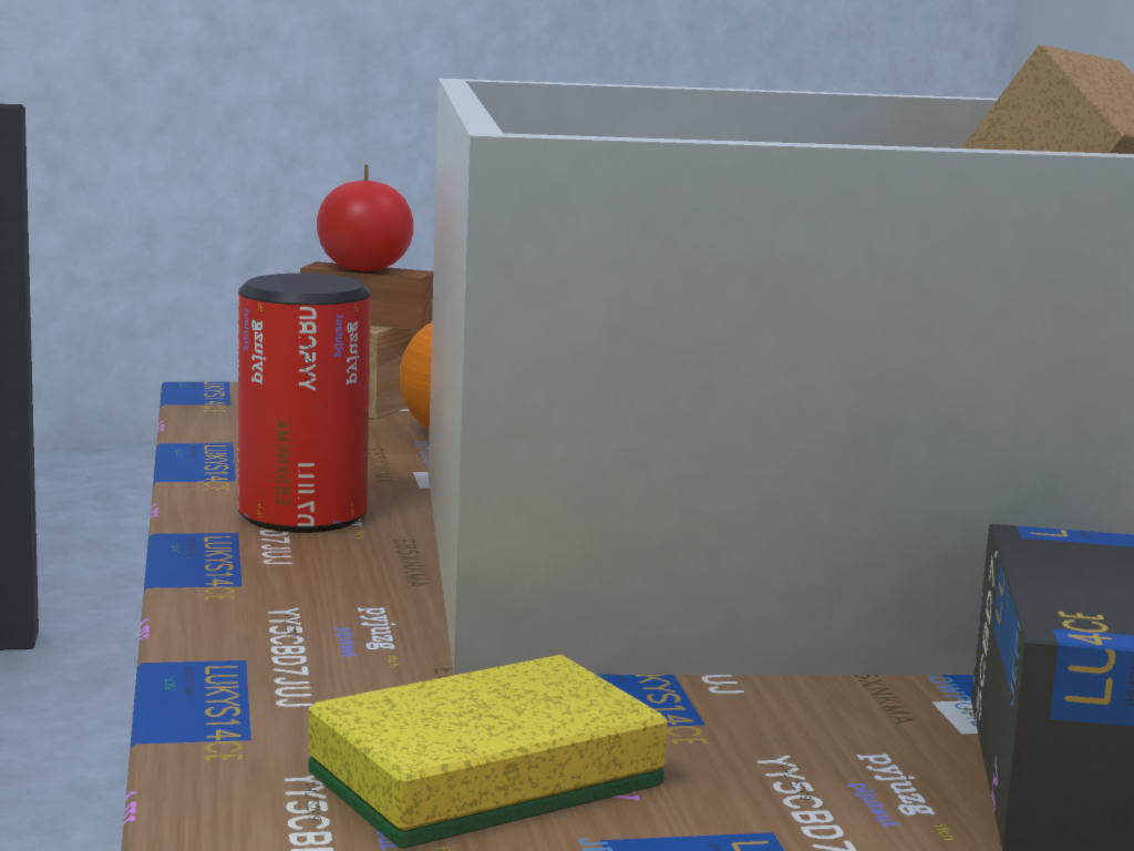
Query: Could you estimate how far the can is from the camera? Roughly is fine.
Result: About 94 centimeters
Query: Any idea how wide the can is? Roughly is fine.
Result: About 6 centimeters
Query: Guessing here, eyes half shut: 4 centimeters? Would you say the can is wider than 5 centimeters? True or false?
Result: True
